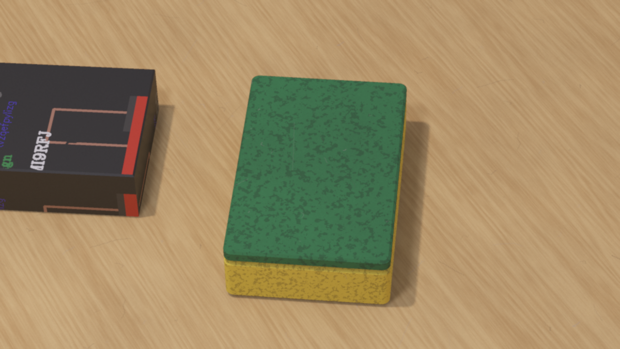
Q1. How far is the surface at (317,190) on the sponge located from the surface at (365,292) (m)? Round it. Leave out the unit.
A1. 0.05

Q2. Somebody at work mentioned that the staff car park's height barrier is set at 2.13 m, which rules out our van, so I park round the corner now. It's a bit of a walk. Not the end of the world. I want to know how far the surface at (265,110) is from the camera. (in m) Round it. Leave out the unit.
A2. 0.91

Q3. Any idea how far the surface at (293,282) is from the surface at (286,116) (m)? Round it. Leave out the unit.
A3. 0.08

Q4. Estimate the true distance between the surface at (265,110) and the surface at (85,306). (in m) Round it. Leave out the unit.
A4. 0.12

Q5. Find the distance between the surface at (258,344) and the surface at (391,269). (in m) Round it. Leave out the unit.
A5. 0.06

